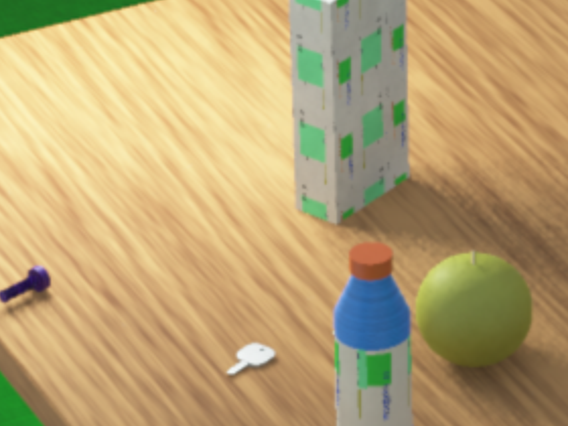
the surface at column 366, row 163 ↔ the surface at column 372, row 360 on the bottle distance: 0.4 m
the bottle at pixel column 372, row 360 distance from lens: 3.1 m
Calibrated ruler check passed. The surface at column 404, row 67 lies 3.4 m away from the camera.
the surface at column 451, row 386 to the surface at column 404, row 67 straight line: 0.3 m
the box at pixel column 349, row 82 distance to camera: 3.3 m
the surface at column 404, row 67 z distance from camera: 3.4 m
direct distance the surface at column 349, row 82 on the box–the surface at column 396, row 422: 0.3 m
